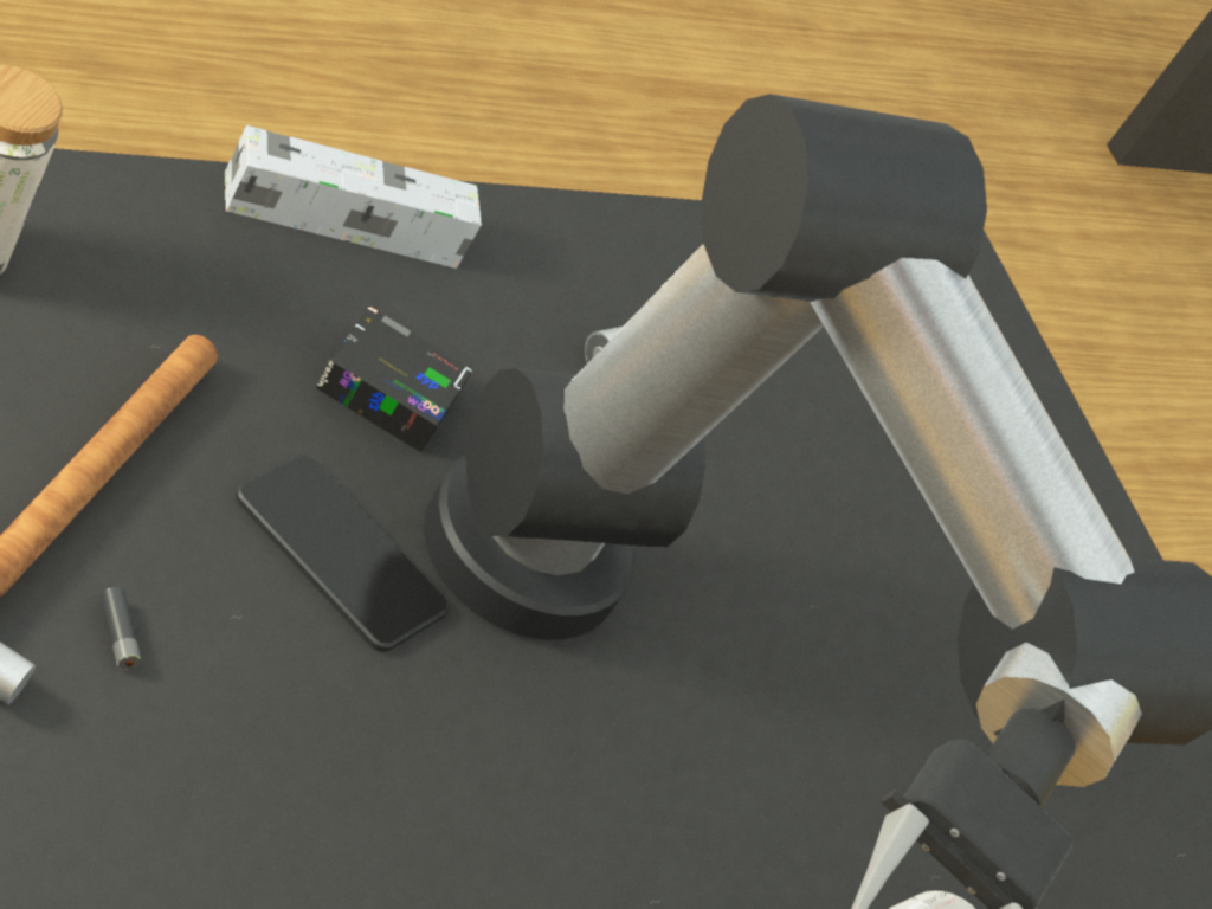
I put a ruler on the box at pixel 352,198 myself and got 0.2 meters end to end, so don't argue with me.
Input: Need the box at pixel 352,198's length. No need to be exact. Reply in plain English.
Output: According to the information above, 0.2 meters.
